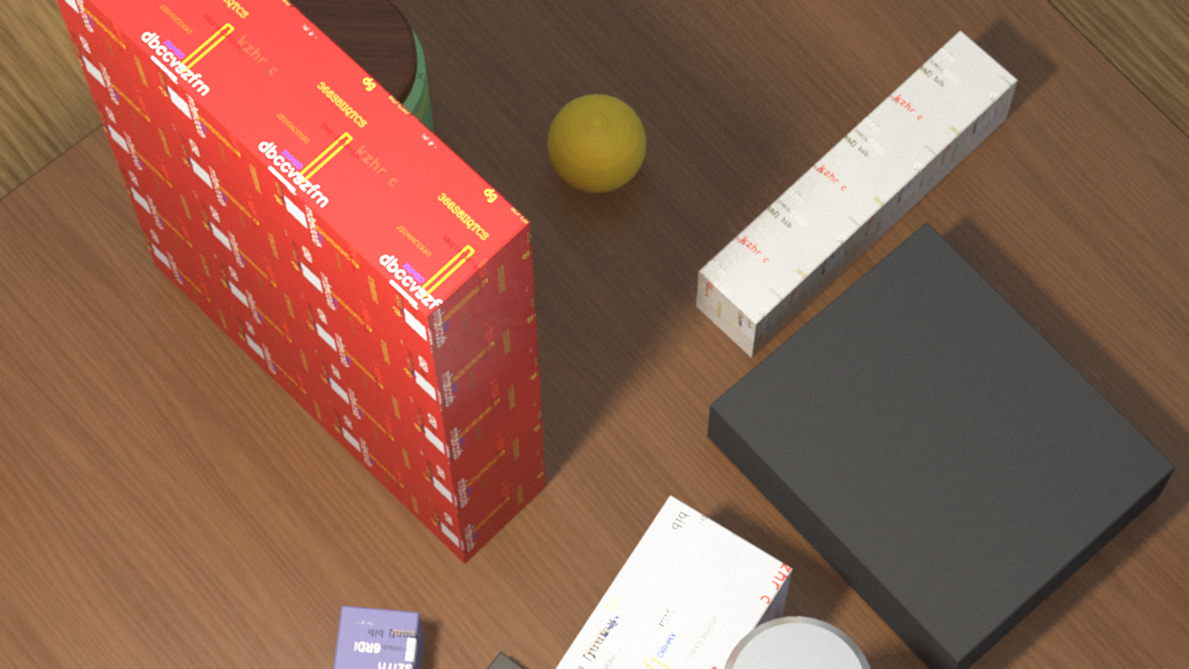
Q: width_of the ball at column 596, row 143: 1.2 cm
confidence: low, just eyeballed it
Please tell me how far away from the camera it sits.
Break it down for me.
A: Physical size ≈ 4.8 cm
Endpoints: (548, 143), (645, 143)
Size in pixels = 645 - 548 = 97 px
Focal length ≈ 2930 px
Depth = focal length * physical size / size in pixels = 2930 * 4.8 / 97 = 145.0 cm
